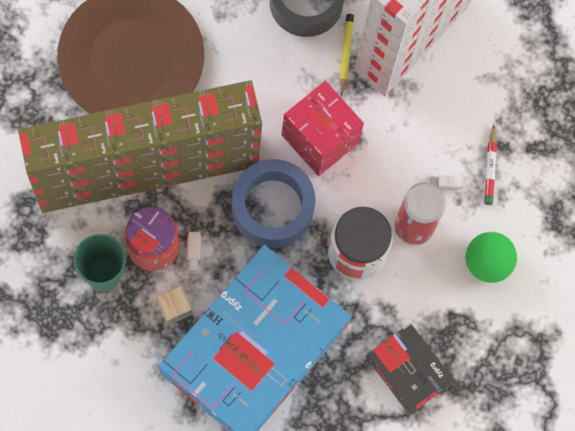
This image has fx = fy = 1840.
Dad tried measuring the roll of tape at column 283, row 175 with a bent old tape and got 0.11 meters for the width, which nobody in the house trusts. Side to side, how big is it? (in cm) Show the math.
Depth ≈ 240.0 cm
Edge pixels: (232, 203), (315, 203)
Size in the image = 315 - 232 = 83 px
Actual size = depth · size in the image / focal length = 240.0 · 83 / 1840 = 10.8 cm
